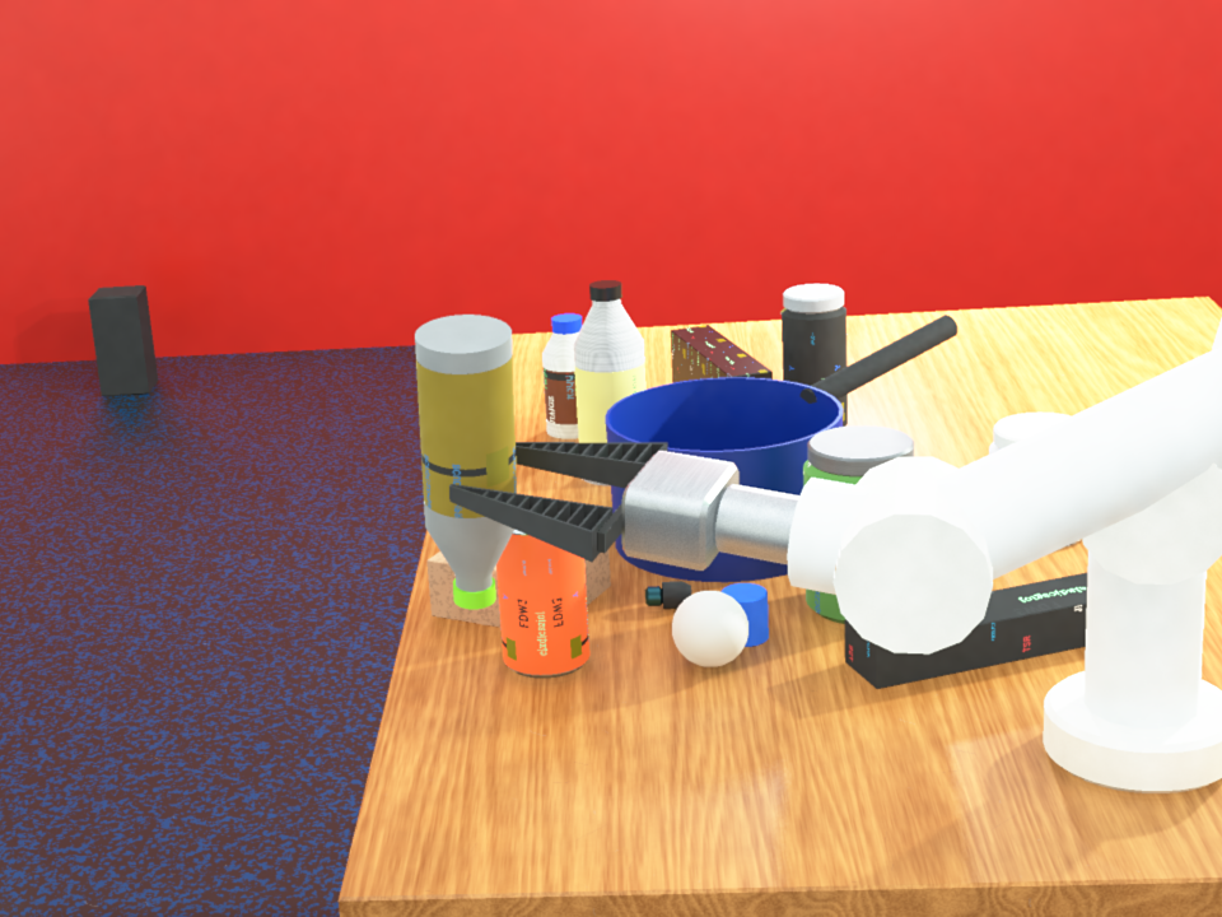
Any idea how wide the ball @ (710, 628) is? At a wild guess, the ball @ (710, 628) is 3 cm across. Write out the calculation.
Distance from the camera ~ 146.7 cm
Edges: (672, 629), (747, 629)
Apparent size = 747 - 672 = 75 px
Focal length ~ 1990 px
True size = distance from the camera * apparent size / focal length = 146.7 * 75 / 1990 = 5.5 cm
